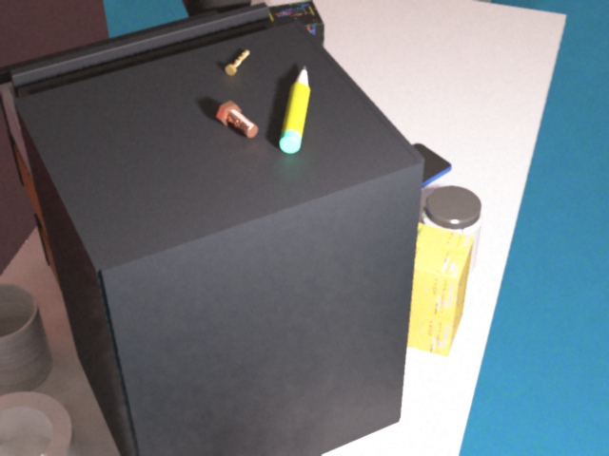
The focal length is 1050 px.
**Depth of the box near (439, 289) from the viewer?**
Its depth is about 1.115 m.

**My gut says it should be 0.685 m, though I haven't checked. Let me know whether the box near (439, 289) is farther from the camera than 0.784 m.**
Yep.

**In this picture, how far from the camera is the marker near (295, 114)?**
It's about 0.892 m away.

